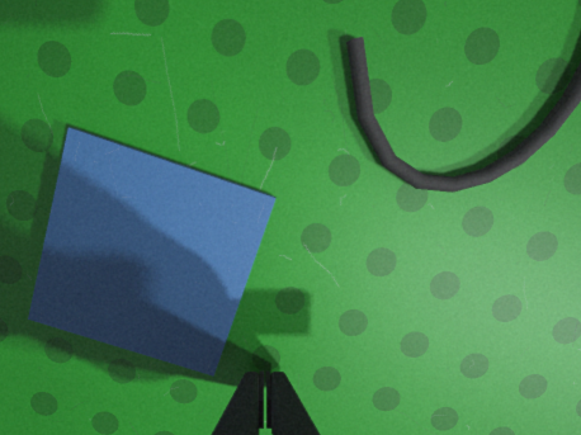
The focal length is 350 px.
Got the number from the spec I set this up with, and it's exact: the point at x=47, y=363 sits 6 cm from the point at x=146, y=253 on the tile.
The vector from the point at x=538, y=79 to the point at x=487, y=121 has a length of 1.8 cm.
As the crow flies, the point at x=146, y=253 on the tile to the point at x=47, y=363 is 6 cm.
